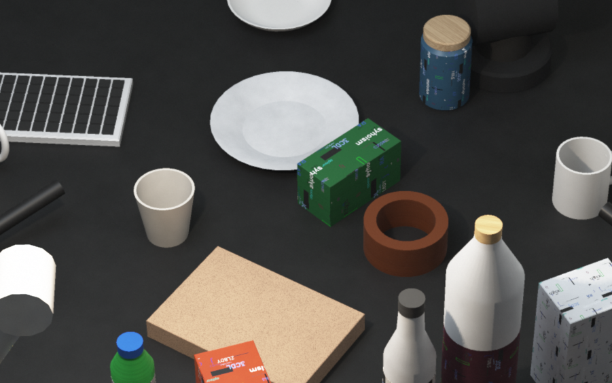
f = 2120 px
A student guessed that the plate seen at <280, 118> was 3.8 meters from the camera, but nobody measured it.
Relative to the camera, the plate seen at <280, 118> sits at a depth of 2.9 meters.
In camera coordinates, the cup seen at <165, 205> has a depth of 2.75 meters.
